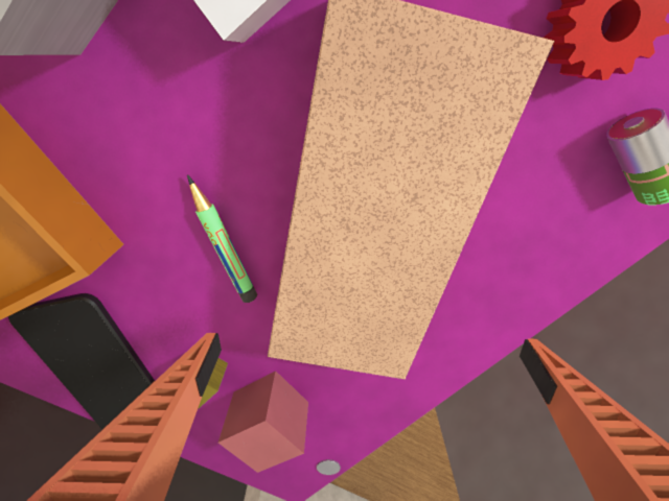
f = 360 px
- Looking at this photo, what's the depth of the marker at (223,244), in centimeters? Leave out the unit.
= 24.1
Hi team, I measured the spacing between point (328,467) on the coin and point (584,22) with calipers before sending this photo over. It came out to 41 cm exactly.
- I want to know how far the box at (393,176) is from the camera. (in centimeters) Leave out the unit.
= 18
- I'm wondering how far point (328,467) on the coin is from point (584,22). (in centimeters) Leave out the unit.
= 41
